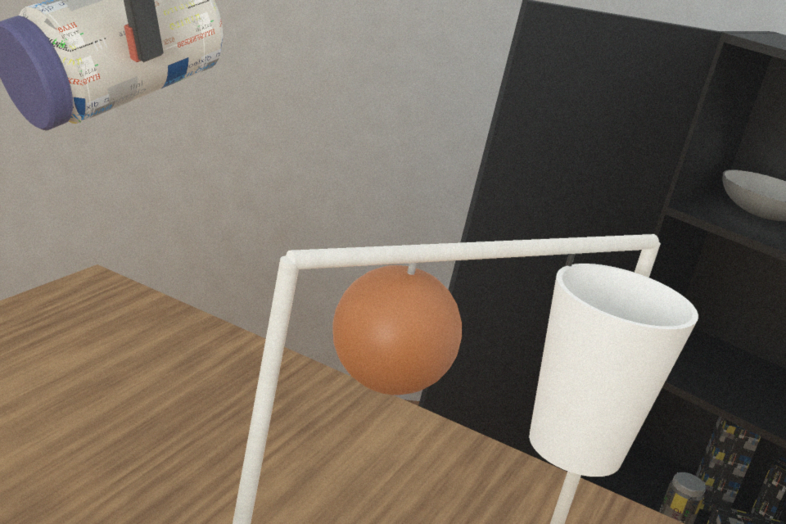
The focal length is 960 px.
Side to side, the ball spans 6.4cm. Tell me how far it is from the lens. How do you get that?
Actual size: about 6.4 cm (from the question)
Endpoints: (351, 284), (442, 375)
Apparent size = sqrt((442 - 351)^2 + (375 - 284)^2) = 129 px
Depth = focal length * actual size / apparent size = 960 * 6.4 / 129 = 47.6 cm
